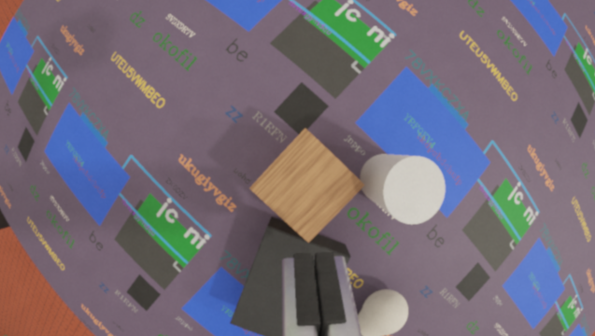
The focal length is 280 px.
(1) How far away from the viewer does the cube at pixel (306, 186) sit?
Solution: The depth is 13 cm.
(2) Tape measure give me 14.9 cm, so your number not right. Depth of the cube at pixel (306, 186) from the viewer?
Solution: Using the given value, 14.9 cm.
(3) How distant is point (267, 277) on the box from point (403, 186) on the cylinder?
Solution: 10.2 cm
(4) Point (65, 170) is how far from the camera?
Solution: It's 19.7 cm away.
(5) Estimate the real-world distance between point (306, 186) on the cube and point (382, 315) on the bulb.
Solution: It comes to 10.4 cm.
